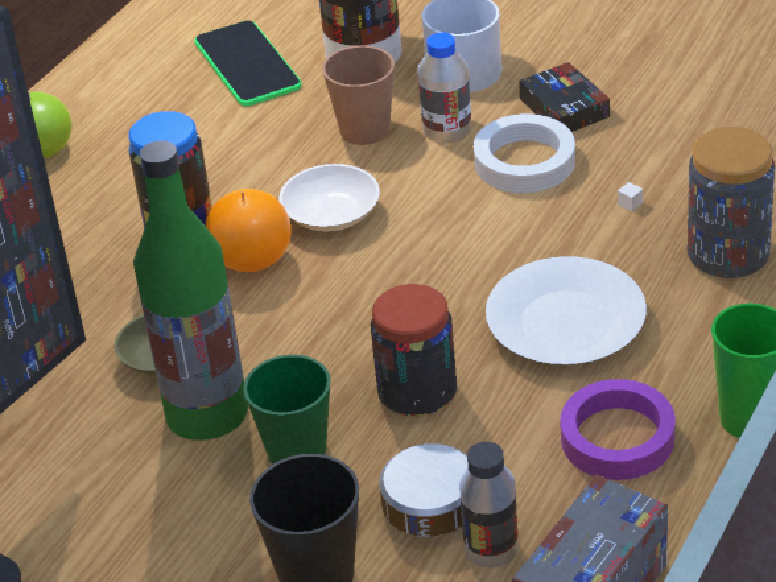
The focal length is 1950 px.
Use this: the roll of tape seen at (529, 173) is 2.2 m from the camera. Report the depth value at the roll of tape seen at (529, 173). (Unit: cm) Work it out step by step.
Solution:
Distance: about 220.0 cm (your figure)
There's nothing to calculate: the depth is 220.0 cm.
